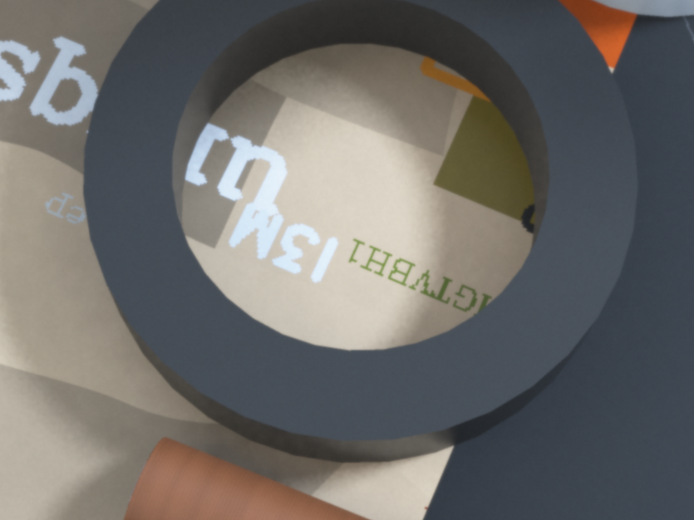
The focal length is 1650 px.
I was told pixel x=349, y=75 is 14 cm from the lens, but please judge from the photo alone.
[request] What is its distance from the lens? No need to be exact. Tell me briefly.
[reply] Close to 36 cm.
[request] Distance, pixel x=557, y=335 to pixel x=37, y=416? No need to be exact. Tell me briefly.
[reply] Approximately 11 cm.
